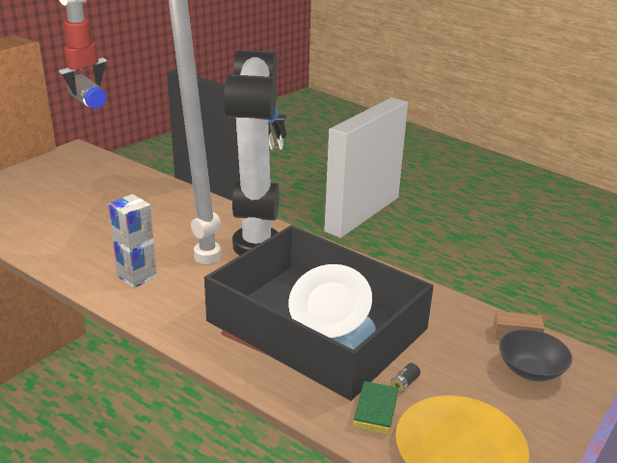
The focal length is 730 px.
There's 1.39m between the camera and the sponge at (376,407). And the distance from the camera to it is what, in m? 1.39
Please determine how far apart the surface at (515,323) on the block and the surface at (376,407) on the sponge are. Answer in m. 0.41
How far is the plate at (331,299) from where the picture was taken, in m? 1.56
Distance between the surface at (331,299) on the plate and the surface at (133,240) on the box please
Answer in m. 0.49
